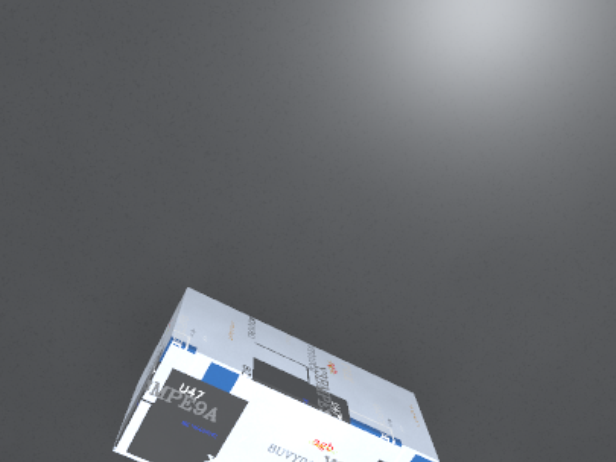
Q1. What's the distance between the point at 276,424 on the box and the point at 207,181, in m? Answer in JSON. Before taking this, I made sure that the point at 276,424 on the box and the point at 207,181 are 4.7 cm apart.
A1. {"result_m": 0.047}

